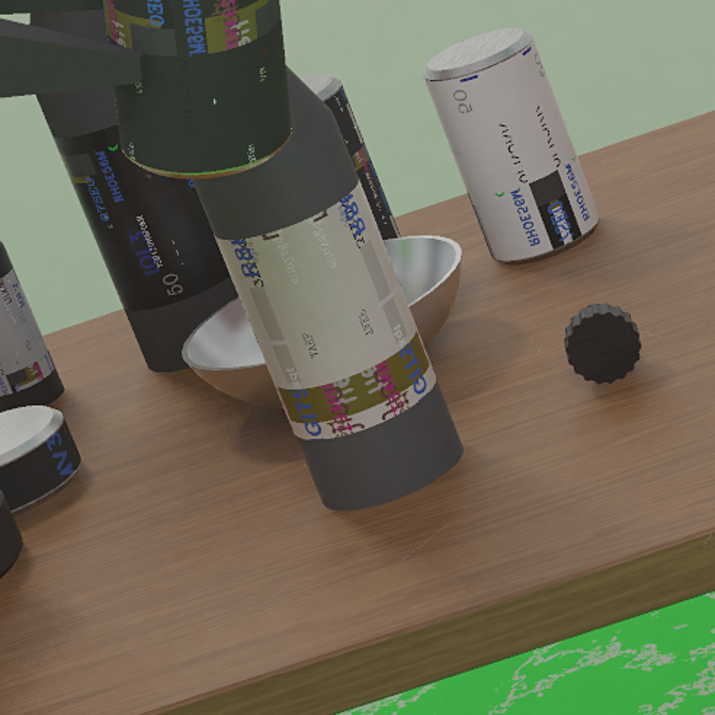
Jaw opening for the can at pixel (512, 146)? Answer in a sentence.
Edge to edge, the can at pixel (512, 146) spans 0.06 m.
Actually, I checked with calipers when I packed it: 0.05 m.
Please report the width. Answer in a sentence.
In reality, the can at pixel (512, 146) is 0.05 m wide.
